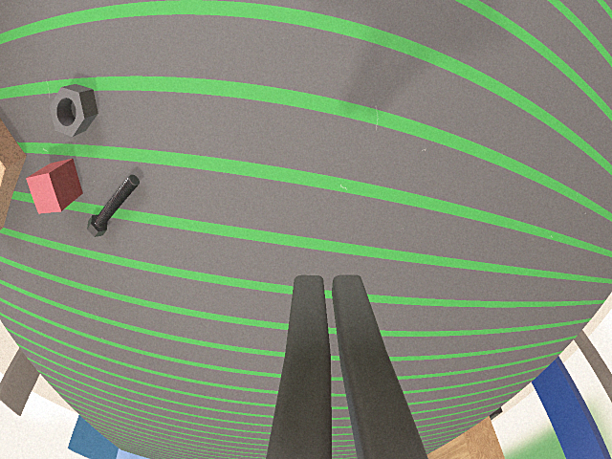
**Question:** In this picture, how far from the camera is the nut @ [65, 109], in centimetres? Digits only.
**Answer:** 13.8

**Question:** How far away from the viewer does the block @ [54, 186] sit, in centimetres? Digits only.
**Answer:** 14.6

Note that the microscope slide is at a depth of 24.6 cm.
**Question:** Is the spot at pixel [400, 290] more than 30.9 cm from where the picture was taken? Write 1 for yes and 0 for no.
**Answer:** 0

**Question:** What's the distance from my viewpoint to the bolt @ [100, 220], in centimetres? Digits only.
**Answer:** 18.2

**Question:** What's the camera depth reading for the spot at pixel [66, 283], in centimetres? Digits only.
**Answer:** 23.2

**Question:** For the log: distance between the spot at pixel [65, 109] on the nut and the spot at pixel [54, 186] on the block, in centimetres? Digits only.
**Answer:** 5.6

